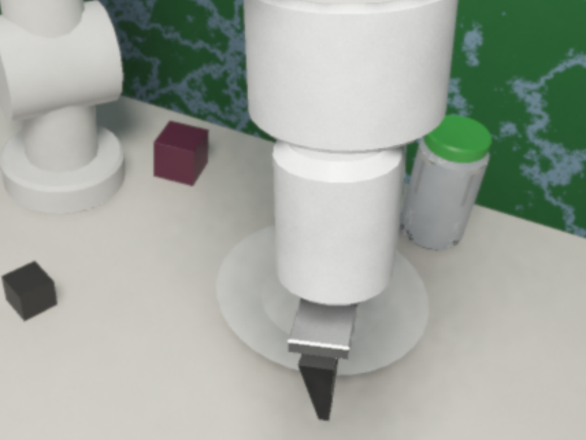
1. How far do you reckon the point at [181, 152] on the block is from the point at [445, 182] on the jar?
~0.265 m
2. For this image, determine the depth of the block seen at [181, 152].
~0.792 m
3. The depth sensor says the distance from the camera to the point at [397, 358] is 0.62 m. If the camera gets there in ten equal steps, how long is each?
0.062 m
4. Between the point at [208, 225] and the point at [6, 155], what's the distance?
~0.205 m
